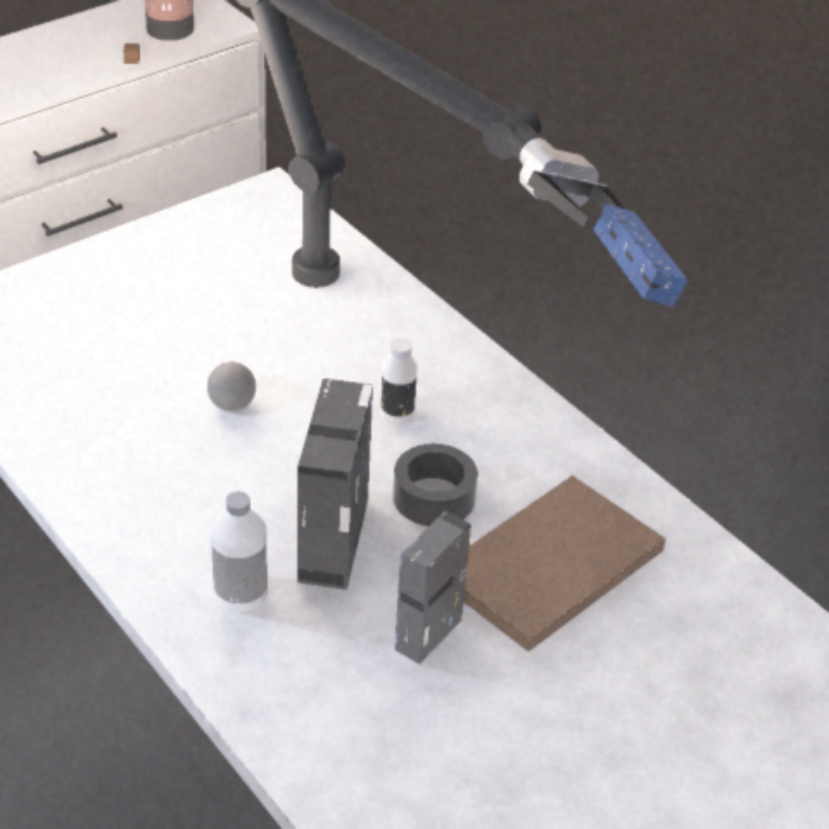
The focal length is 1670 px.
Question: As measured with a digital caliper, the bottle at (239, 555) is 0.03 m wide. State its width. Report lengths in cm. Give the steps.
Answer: Physical size = 3.0 cm (as stated)
There's nothing to calculate: the width is 3.0 cm.
